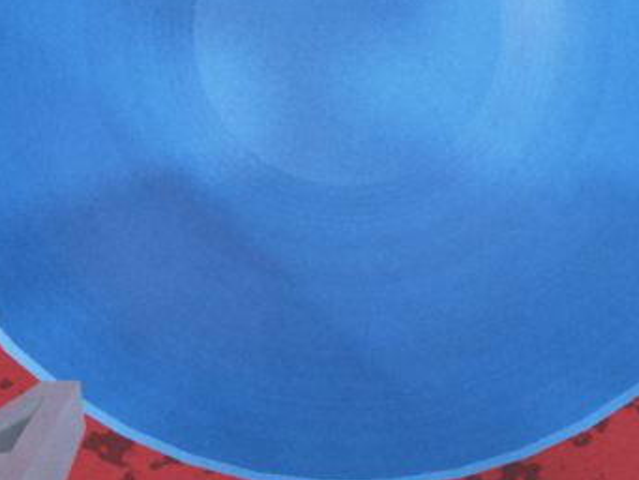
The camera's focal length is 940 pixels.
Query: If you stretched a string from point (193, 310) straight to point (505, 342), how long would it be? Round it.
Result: Around 3 in.
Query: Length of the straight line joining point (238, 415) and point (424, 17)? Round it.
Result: roughly 4 in
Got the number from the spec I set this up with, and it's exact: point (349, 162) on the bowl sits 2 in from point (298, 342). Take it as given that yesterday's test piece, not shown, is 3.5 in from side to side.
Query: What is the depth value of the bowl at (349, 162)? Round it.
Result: 10 in from the camera.
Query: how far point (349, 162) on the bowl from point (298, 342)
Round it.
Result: It comes to 2 in.
